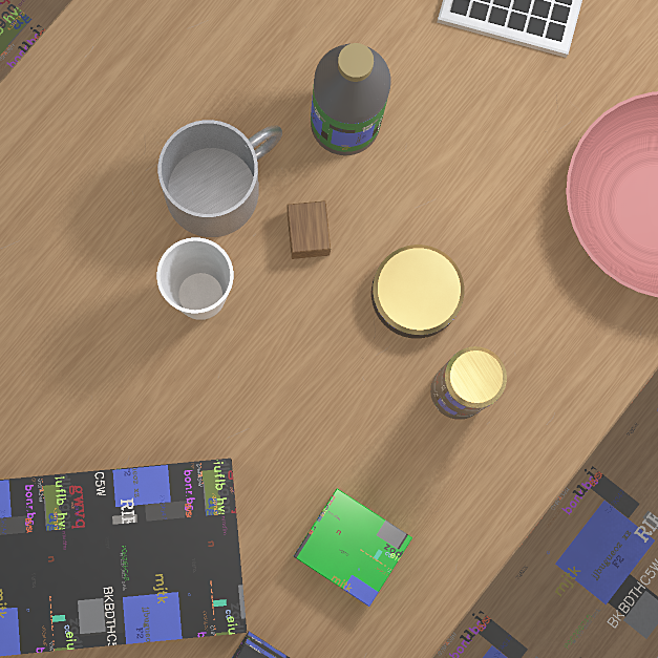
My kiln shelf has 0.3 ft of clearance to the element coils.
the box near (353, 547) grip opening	0.3 ft
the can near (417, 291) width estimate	0.3 ft
